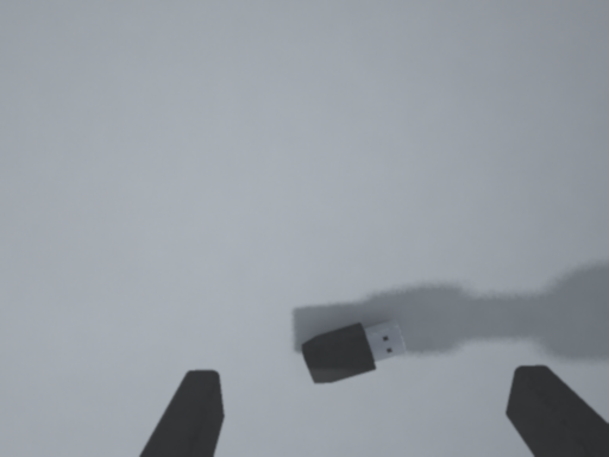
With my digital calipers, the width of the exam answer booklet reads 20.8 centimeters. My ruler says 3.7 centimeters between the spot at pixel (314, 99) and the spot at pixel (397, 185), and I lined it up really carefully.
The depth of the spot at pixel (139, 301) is 11.9 centimeters.
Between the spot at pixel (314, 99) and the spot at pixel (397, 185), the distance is 3.7 centimeters.
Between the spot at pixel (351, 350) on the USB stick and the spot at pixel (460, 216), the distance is 5.8 centimeters.
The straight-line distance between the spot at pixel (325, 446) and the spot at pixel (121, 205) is 12.4 centimeters.
